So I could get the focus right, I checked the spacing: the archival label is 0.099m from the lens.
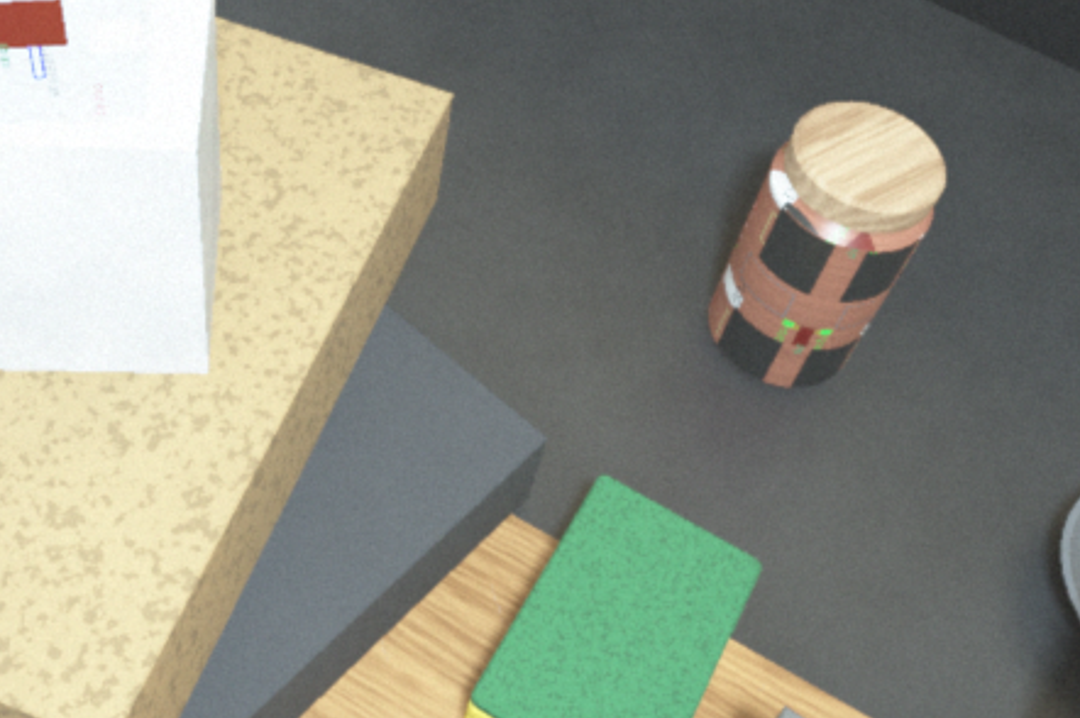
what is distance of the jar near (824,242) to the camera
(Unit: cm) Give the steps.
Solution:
Actual span ~ 5.8 cm
Edge pixels: (752, 208), (894, 279)
Apparent span = sqrt((894 - 752)**2 + (279 - 208)**2) = 159 px
Focal length ~ 1280 px
Depth = focal length * actual span / apparent span = 1280 * 5.8 / 159 = 46.7 cm
